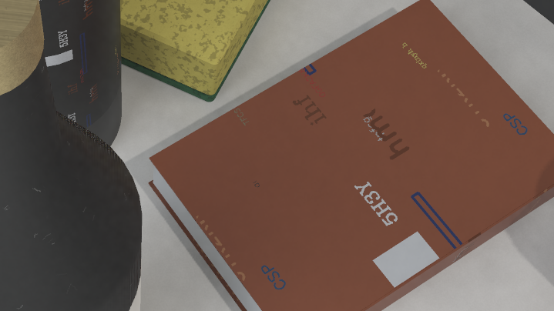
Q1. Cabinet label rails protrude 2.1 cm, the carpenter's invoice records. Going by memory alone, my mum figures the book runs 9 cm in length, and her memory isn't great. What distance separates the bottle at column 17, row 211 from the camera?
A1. About 27.3 cm

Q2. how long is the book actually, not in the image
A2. About 17.8 cm

